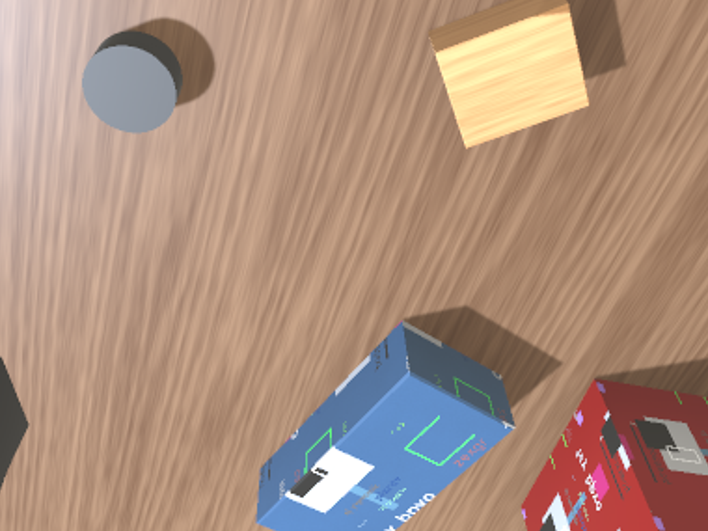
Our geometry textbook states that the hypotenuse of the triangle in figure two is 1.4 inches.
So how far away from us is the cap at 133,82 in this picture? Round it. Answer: About 8 inches.
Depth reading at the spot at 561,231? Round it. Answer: About 9 inches.
